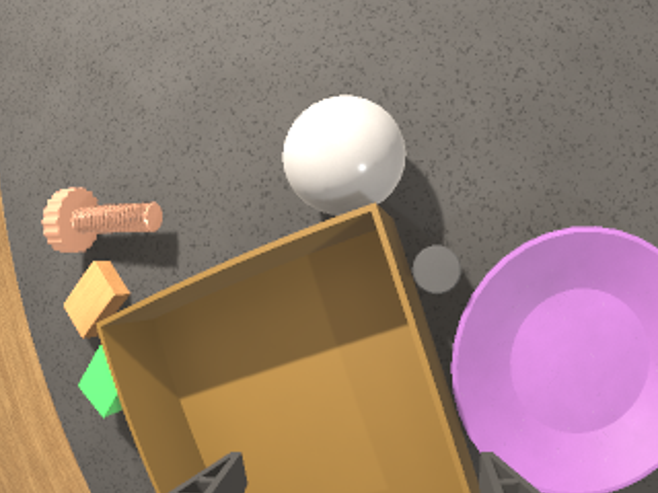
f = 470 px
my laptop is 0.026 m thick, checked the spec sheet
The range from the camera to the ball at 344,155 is 0.22 m.
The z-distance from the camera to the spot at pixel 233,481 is 0.11 m.
